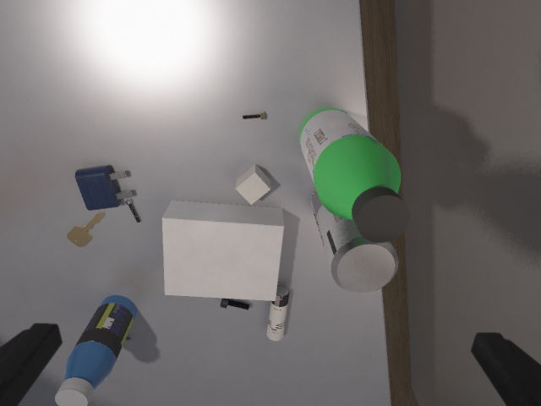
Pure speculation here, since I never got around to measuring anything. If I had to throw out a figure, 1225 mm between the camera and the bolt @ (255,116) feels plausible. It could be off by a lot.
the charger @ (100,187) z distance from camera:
376 mm
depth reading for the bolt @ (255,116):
362 mm
